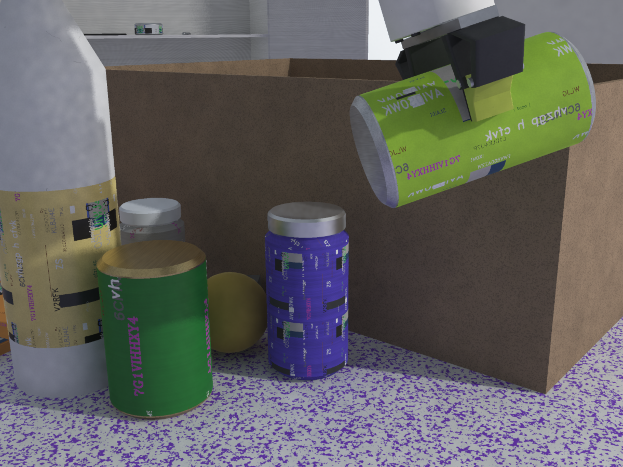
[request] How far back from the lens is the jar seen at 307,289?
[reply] 19.6 inches
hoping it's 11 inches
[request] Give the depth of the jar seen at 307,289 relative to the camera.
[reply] 19.6 inches
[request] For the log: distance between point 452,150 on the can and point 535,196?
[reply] 5.6 inches
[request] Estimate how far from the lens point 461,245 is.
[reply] 20.4 inches
